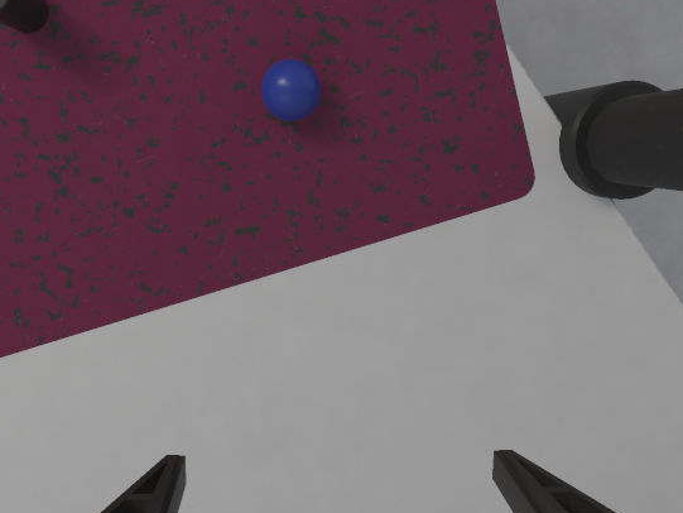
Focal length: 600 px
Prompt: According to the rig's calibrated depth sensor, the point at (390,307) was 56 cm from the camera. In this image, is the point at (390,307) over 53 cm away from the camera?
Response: Yes

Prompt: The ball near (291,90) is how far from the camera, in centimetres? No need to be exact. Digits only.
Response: 47

